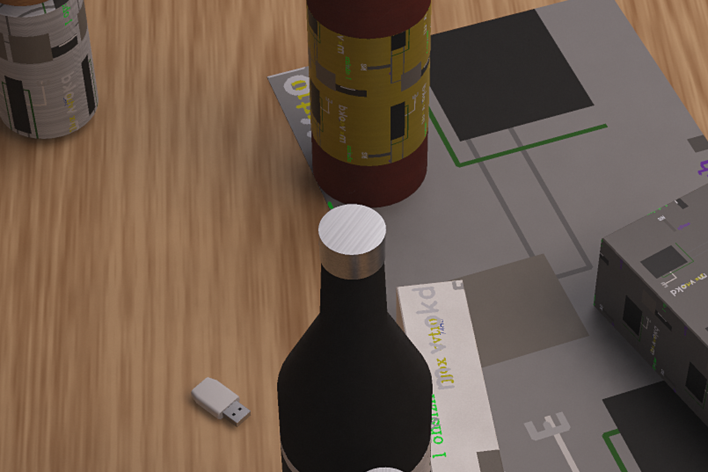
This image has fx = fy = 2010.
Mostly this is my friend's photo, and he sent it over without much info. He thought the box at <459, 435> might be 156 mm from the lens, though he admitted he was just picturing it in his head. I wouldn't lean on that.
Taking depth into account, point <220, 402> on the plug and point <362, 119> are 197 mm apart.
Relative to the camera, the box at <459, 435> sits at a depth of 1139 mm.
